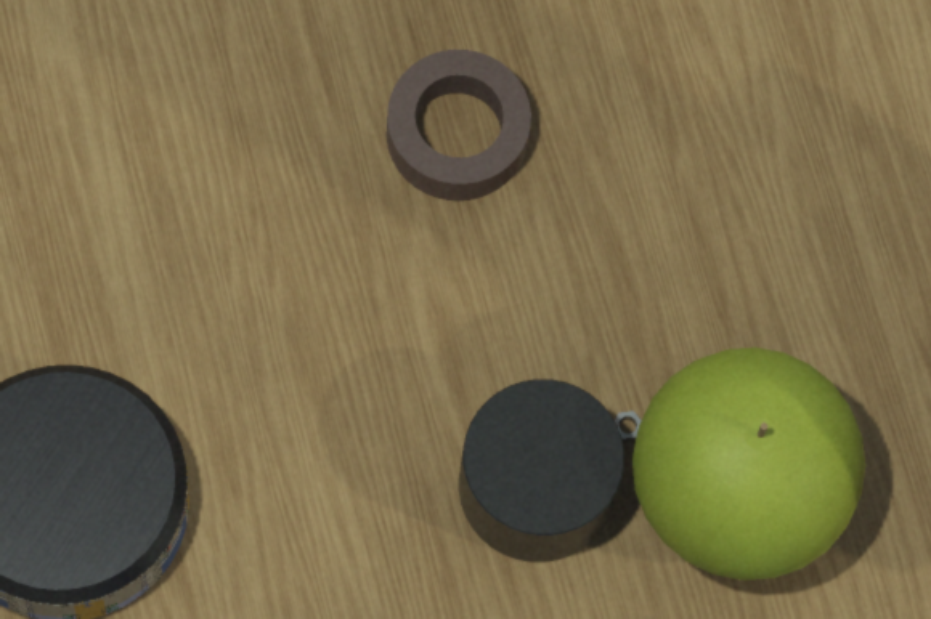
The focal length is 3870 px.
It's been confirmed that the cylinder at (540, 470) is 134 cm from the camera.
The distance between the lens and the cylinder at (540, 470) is 134 cm.
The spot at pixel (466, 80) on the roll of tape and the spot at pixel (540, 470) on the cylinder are 16 cm apart.
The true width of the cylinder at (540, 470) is 5 cm.
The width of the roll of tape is 5 cm.
